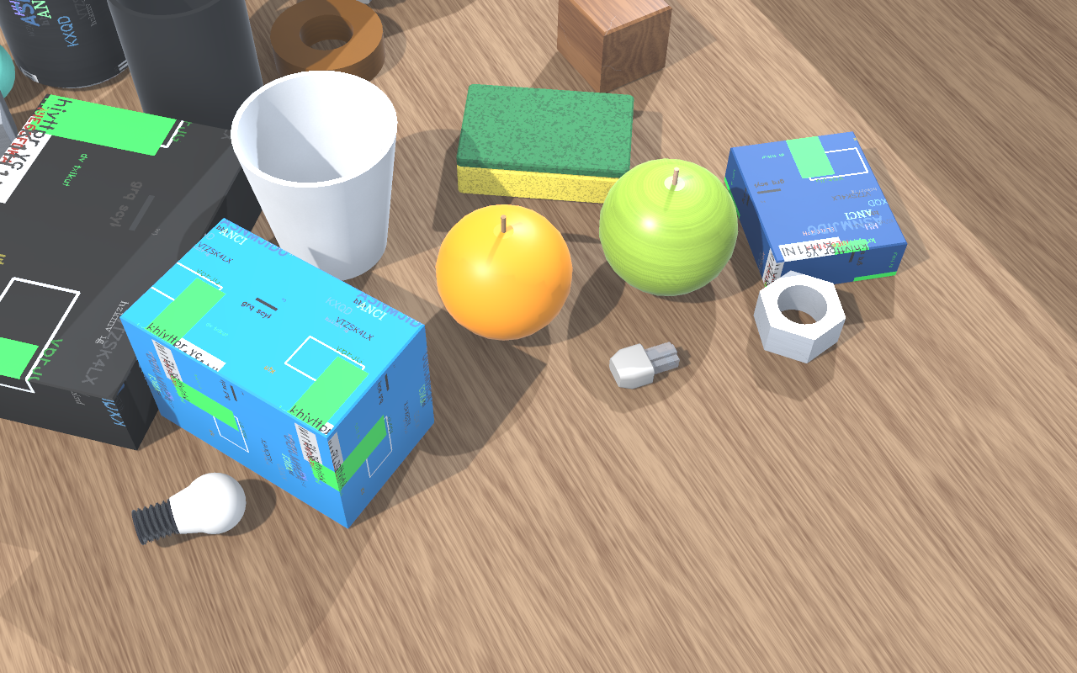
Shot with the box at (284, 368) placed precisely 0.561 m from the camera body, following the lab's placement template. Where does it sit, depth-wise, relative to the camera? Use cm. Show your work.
Depth = 56.1 cm (your figure)
There's nothing to calculate: the depth is 56.1 cm.
